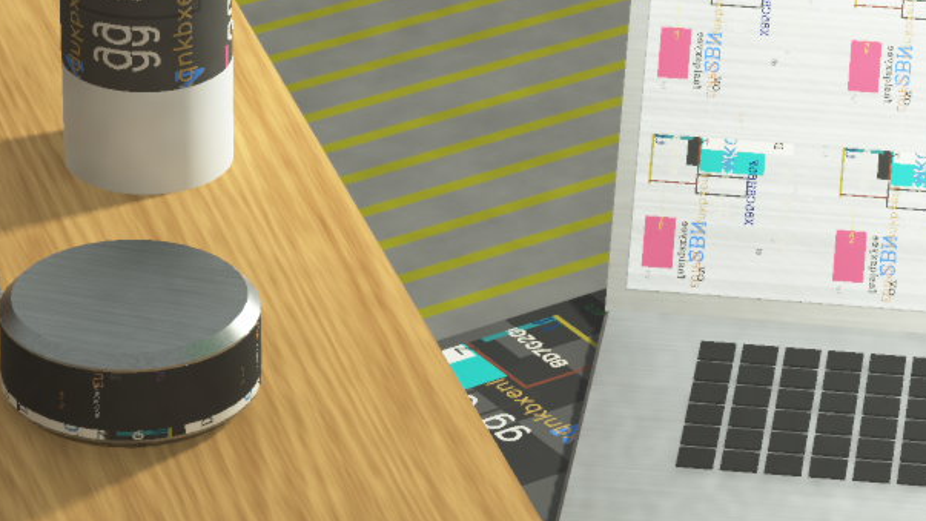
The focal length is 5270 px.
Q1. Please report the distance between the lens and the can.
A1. 5.5 feet

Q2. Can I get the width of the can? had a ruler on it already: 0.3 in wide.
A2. It looks closer to 0.3 feet, so I'd double-check that 0.3 in.

